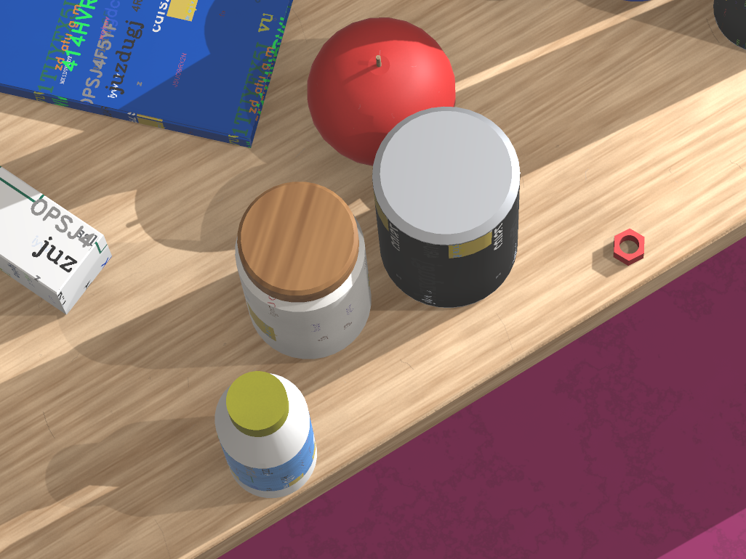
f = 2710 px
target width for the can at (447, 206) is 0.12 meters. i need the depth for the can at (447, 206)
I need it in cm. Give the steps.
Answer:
Actual size ≈ 7.2 cm
Endpoints: (375, 207), (518, 207)
Size in the image = 518 − 375 = 143 px
Distance from the camera = focal length × actual size ÷ size in the image = 2710 × 7.2 ÷ 143 = 136.4 cm
